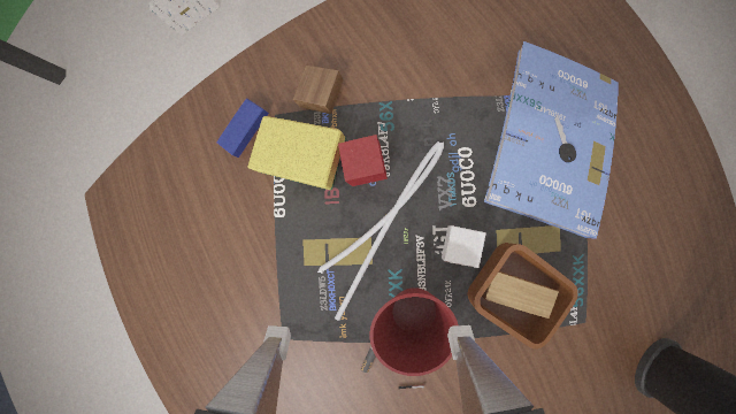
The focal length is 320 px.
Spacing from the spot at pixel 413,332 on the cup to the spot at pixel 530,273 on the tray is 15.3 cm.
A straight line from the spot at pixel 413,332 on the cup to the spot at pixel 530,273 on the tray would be 15.3 cm long.
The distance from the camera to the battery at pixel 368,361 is 34.6 cm.
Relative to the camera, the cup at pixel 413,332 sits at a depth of 34.6 cm.
